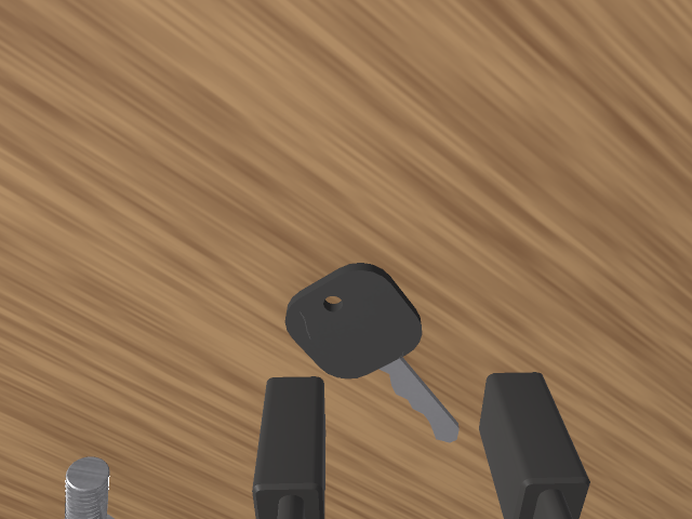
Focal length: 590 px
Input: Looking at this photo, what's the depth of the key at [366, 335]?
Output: 5 inches
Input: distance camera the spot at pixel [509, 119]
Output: 4.1 inches
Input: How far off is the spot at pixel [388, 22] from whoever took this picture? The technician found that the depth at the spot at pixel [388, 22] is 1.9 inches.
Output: 1.9 inches
